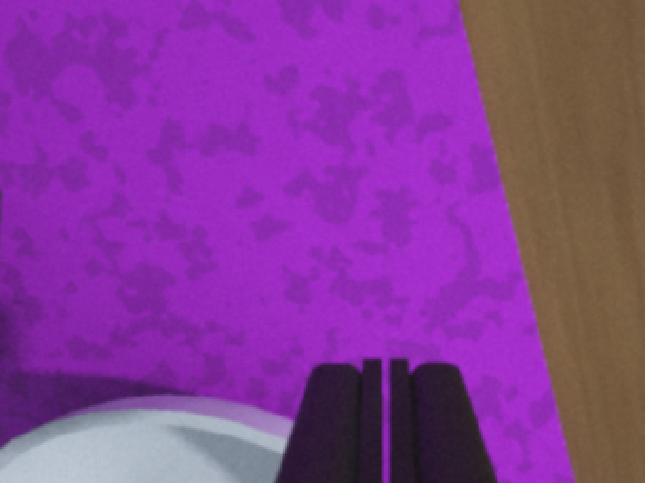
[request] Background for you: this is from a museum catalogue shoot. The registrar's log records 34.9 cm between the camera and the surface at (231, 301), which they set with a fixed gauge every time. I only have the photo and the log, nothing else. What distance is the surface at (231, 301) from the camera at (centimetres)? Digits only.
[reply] 34.9
